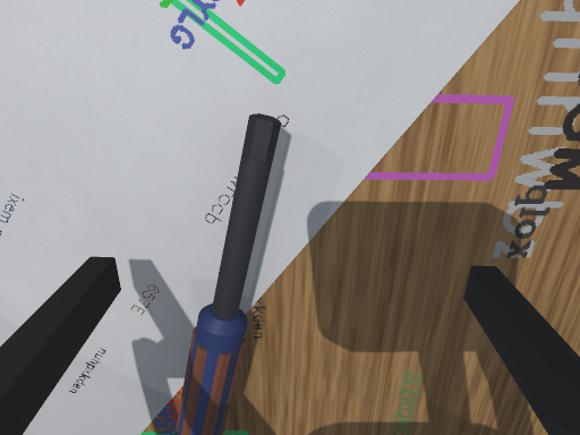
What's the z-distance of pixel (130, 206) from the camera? about 116 millimetres
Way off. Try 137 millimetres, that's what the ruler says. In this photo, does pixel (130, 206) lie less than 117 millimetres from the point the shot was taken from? no
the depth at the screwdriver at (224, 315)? about 140 millimetres
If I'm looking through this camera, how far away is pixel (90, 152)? about 128 millimetres
